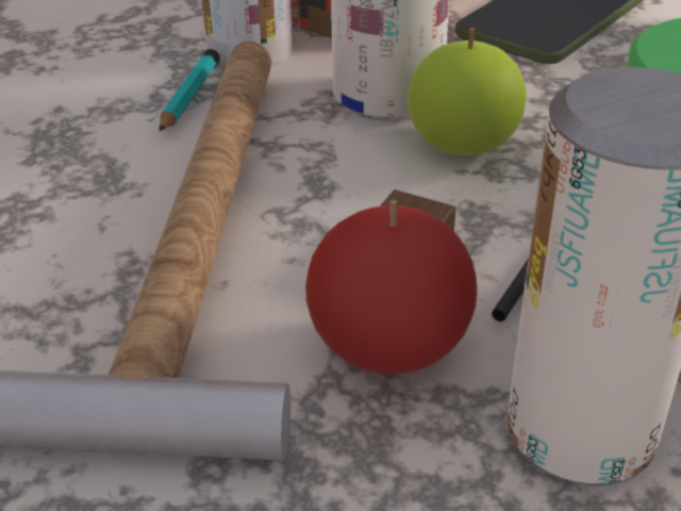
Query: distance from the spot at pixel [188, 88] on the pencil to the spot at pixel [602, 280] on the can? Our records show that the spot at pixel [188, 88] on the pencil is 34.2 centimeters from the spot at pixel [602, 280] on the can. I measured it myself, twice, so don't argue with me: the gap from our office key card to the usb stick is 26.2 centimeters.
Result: 34.2 centimeters
